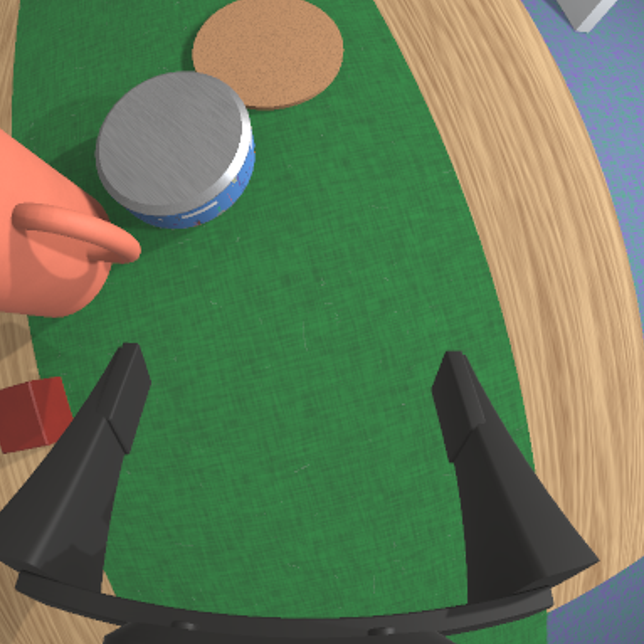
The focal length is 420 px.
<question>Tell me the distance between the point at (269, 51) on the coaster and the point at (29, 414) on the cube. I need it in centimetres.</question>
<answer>About 25.3 centimetres</answer>
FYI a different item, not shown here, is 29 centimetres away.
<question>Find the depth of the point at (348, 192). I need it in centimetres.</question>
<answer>About 22.5 centimetres</answer>
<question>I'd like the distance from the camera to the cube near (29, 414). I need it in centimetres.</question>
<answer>About 17.4 centimetres</answer>
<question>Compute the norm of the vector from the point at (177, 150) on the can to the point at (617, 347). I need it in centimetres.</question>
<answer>About 29.6 centimetres</answer>
